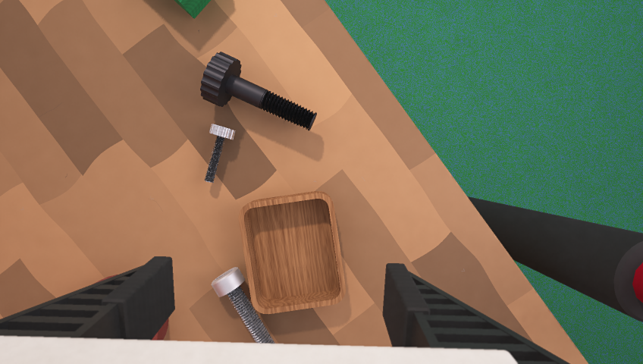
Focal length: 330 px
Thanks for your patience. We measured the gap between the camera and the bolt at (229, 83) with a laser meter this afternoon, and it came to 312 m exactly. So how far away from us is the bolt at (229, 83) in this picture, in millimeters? 312 m can't be right. It looks like about 312 millimetres.
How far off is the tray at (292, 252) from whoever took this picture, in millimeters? 351 millimetres
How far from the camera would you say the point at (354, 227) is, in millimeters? 354 millimetres
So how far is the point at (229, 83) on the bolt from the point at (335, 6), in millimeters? 827 millimetres
